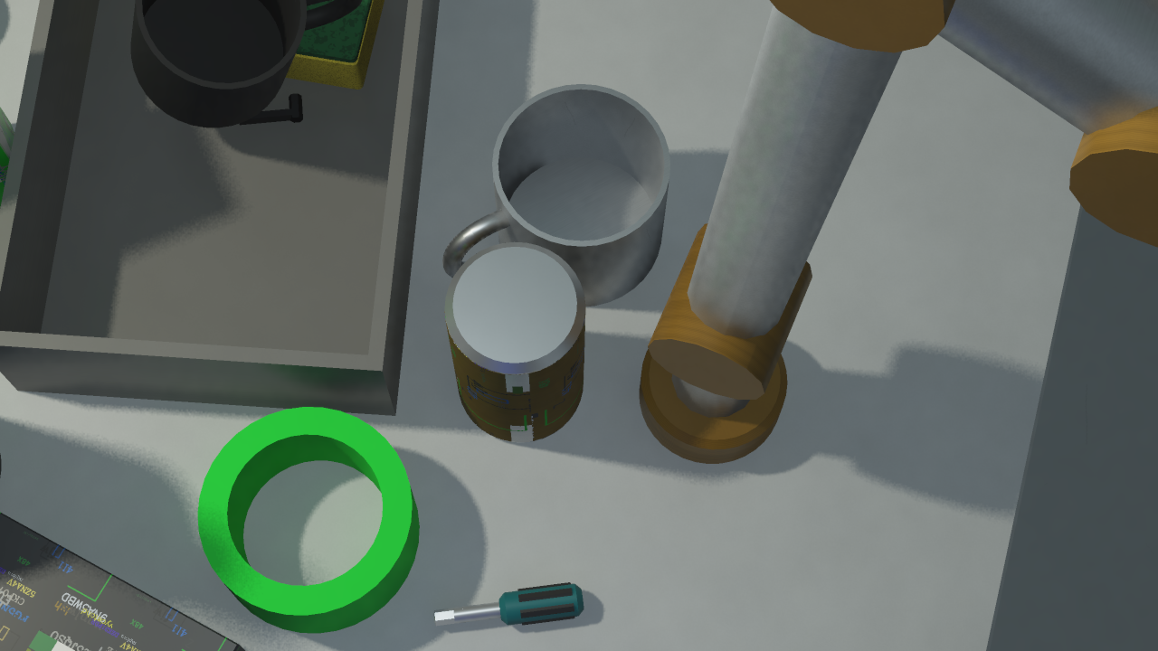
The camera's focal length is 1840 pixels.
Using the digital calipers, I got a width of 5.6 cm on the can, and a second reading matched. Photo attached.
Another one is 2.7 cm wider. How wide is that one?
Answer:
8.3 cm
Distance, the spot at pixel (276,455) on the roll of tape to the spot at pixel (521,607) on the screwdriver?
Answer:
13 cm
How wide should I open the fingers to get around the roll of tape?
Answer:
9.2 cm
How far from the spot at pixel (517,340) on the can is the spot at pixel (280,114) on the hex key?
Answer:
21.9 cm
